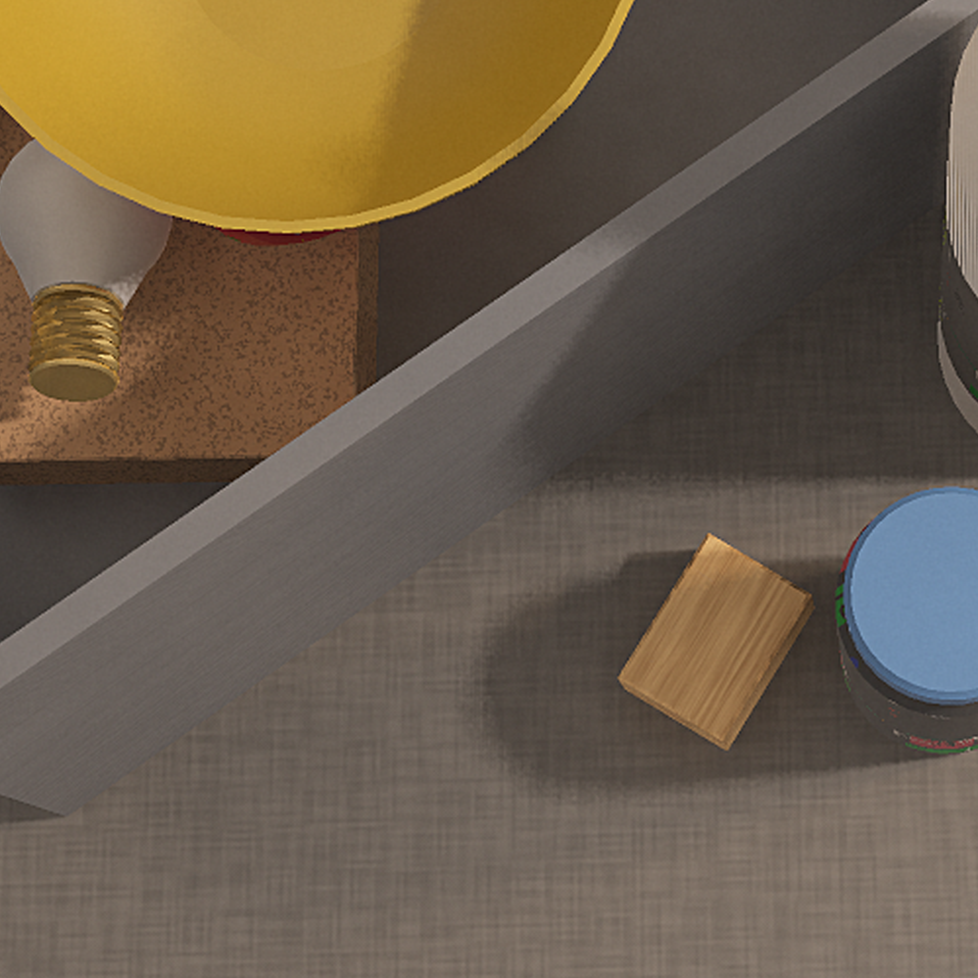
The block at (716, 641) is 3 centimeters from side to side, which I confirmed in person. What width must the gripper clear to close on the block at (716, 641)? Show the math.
Real size ≈ 3.0 cm, as given
So the width is 3.0 cm.
